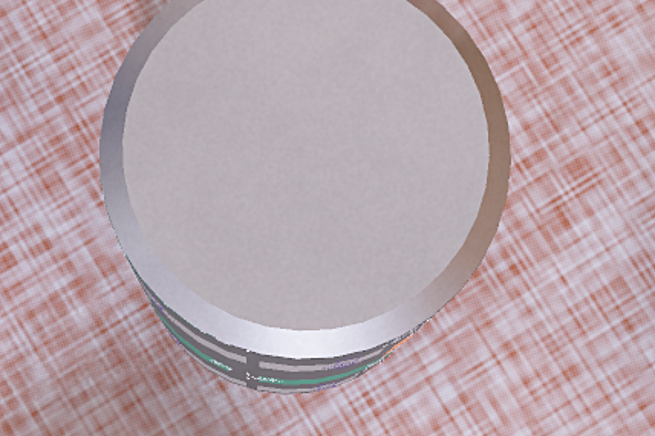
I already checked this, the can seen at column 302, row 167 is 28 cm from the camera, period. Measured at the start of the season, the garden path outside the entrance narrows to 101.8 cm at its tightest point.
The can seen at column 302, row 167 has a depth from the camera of 28 cm.
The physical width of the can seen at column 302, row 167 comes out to 6.5 cm.
